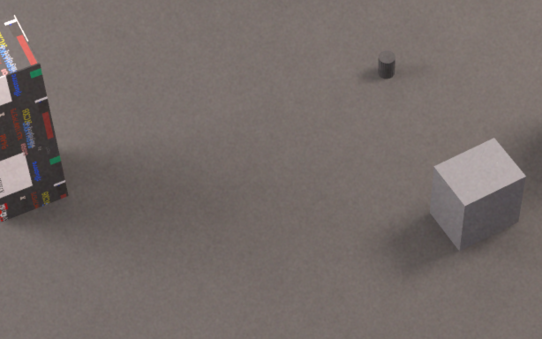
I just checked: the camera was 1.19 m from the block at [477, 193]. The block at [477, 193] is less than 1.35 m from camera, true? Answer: Yes.
